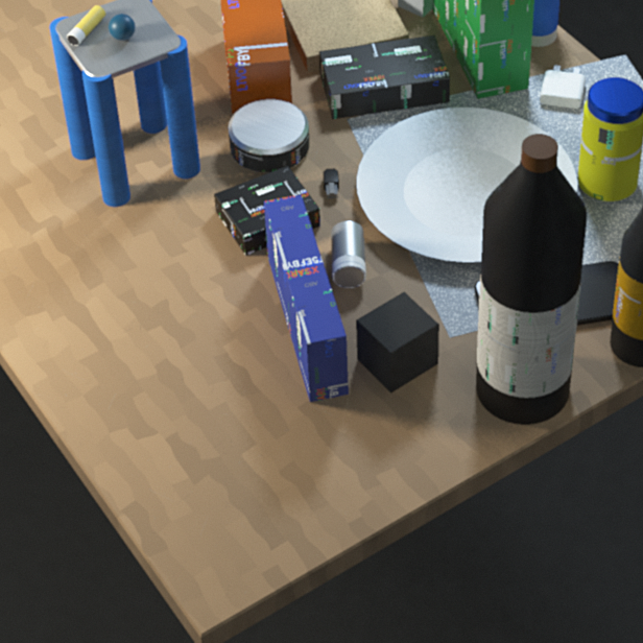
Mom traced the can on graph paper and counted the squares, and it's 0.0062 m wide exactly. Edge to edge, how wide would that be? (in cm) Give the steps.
0.0062 m can't be right, so I'll go by the picture.
Distance from the camera ≈ 190.3 cm
Edge pixels: (229, 138), (308, 133)
Apparent size = √((308 − 229)² + (138 − 133)²) = 79 px
Focal length ≈ 1820 px
Real size = distance from the camera × apparent size ÷ focal length = 190.3 × 79 ÷ 1820 = 8.3 cm
